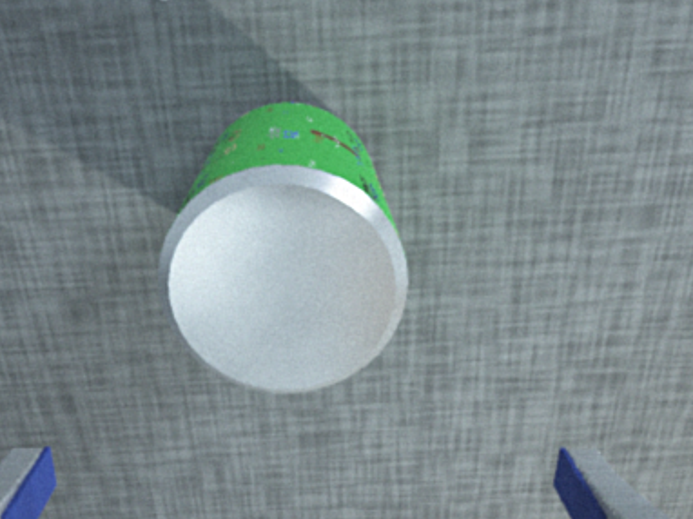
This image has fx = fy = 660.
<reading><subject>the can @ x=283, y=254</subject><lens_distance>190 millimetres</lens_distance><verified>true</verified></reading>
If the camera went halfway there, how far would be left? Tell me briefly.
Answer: It works out to 95 millimetres.
